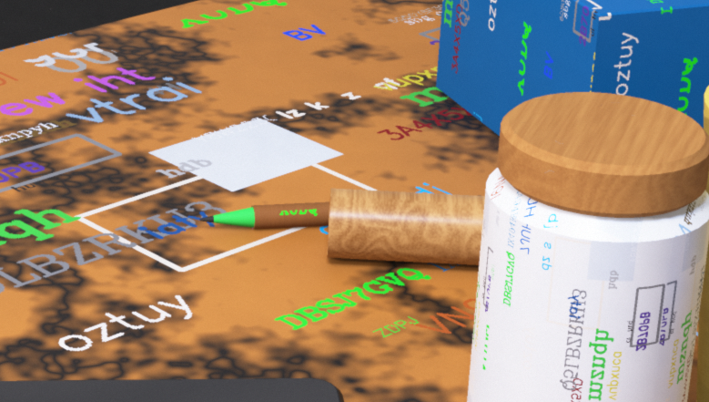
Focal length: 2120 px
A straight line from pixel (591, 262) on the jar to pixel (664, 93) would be 0.262 meters long.
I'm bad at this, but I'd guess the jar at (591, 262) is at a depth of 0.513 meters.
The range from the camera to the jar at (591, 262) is 0.562 meters.
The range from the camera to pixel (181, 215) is 0.781 meters.
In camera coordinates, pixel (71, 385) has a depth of 0.643 meters.
